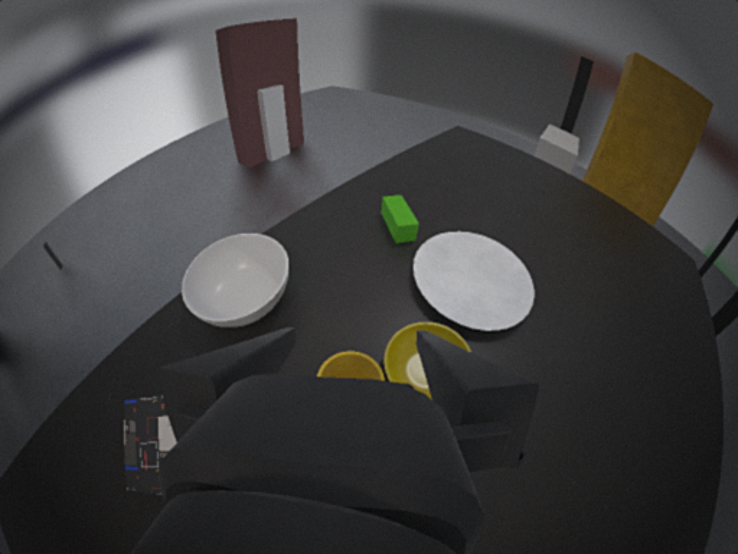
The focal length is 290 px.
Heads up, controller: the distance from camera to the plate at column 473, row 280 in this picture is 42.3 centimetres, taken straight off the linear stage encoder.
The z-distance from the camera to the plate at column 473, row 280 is 42.3 centimetres.
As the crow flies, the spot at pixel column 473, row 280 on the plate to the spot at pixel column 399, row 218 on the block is 15.5 centimetres.
